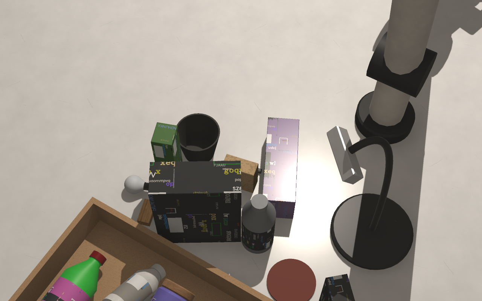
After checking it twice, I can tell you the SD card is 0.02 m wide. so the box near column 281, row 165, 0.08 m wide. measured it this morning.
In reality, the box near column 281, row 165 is 0.08 m wide.
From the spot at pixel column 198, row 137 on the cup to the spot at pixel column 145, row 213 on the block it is 0.26 m.
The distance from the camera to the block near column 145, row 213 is 1.69 m.
